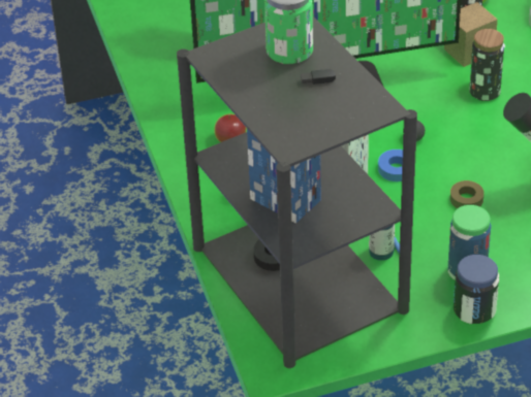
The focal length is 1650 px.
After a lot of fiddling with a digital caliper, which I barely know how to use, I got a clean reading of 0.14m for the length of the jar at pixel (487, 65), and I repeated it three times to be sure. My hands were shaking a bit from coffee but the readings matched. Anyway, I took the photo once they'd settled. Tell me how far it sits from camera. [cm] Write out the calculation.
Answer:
Physical size = 14.0 cm (as stated)
Endpoints: (484, 100), (489, 29)
Size in the image = √((489 − 484)² + (100 − 29)²) = 71 px
Distance from the camera = focal length × physical size / size in the image = 1650 × 14.0 / 71 = 325.4 cm
